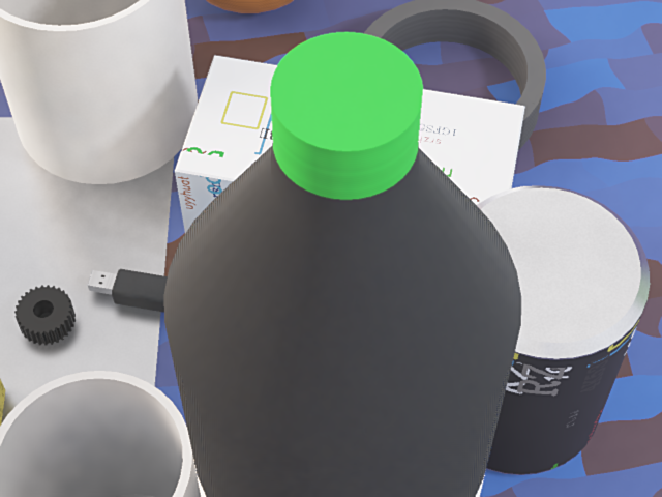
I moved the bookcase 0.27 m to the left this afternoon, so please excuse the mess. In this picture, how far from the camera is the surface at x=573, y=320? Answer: Estimated at 0.459 m.
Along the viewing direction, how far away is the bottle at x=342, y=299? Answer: Around 0.276 m.
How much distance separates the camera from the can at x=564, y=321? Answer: About 0.458 m from the camera.
